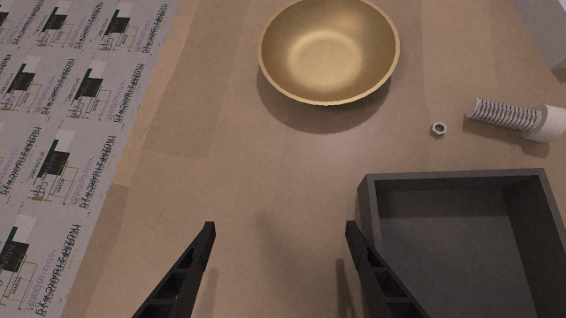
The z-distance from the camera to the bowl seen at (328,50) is 237 mm.
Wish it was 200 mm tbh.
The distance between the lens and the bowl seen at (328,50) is 237 mm.
